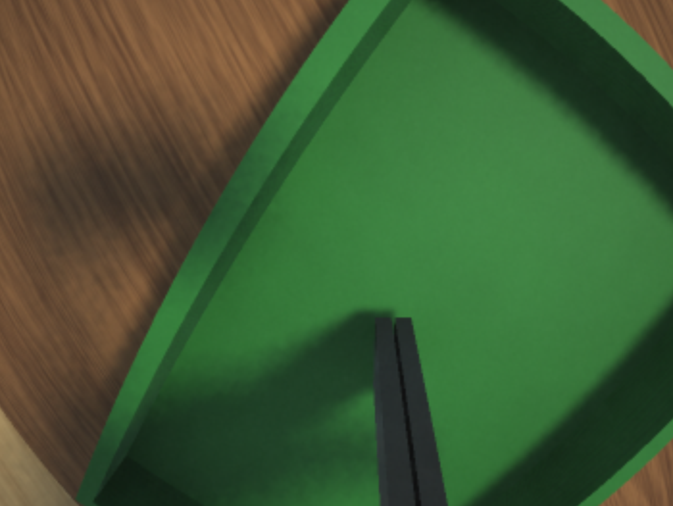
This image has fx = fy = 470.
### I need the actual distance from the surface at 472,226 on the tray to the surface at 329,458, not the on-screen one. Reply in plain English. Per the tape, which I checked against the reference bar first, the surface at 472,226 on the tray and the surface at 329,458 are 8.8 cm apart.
That's given as 8.8 cm.

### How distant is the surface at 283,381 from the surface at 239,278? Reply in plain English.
3.5 cm

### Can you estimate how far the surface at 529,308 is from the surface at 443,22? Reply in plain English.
It comes to 7.9 cm.

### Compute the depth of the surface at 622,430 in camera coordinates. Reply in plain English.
The depth is 11.2 cm.

